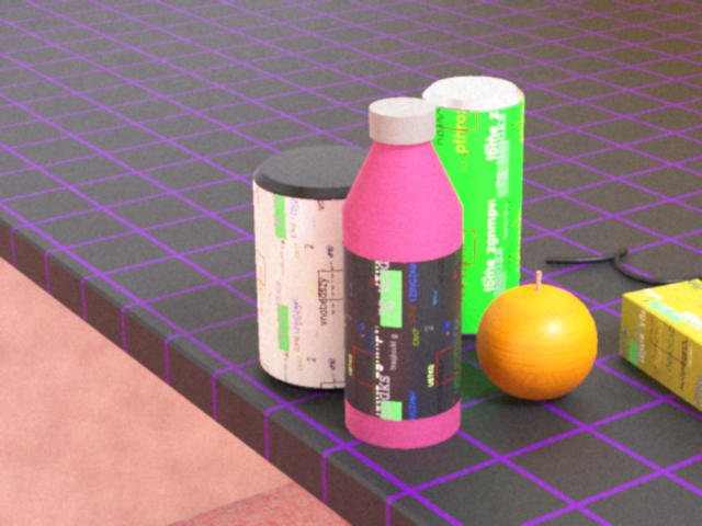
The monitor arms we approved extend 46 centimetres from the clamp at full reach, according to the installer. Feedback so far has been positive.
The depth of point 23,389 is 197 centimetres.
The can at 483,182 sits 84 centimetres from the camera.
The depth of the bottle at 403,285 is 74 centimetres.
